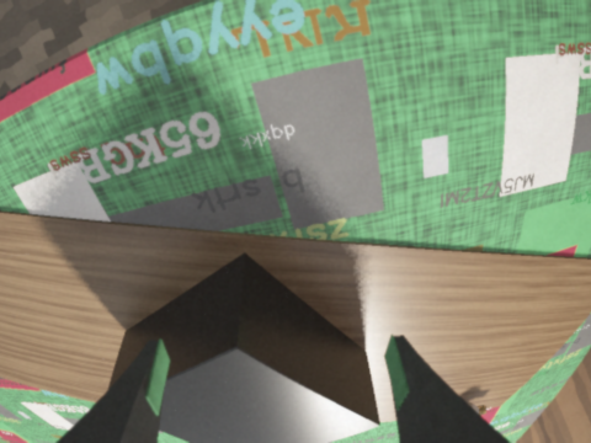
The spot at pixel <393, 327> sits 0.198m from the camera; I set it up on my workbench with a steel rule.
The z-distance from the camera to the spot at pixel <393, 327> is 0.198m.
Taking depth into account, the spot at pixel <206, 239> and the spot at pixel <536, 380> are 0.343m apart.
